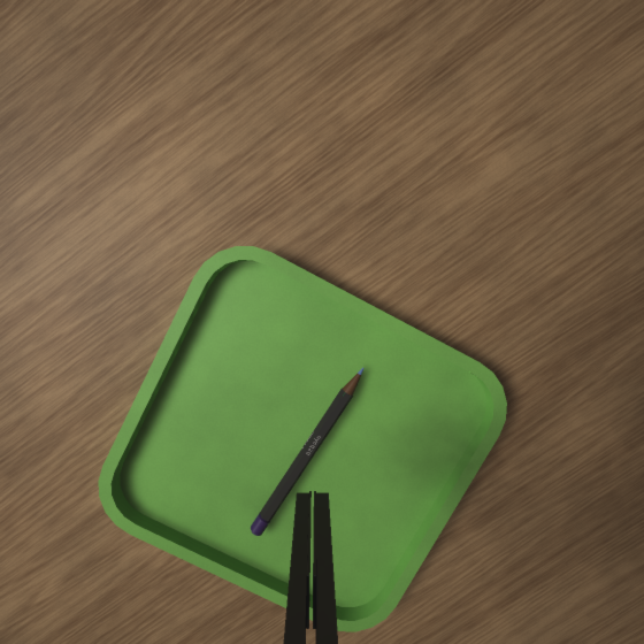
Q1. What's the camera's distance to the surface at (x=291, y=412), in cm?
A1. 18.8 cm

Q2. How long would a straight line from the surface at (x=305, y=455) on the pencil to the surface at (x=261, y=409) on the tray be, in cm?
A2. 3.2 cm

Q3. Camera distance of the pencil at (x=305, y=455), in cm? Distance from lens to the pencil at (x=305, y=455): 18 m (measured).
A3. I think there's been a mix-up: it looks like 18.4 cm, not 18 m.

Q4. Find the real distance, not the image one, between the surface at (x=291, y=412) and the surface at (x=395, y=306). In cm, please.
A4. 7.6 cm

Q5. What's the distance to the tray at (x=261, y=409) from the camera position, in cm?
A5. 18.8 cm

